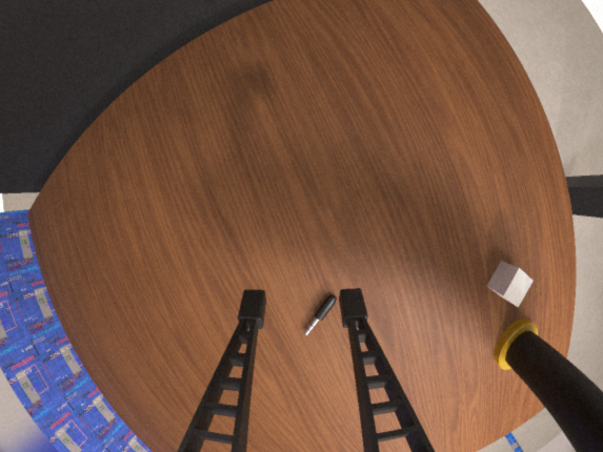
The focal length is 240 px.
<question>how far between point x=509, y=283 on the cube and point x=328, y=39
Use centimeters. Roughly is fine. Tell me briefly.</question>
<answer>Estimated: 39 cm.</answer>
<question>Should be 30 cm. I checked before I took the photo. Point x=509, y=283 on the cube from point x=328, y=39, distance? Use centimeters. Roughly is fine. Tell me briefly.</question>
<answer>30 cm</answer>
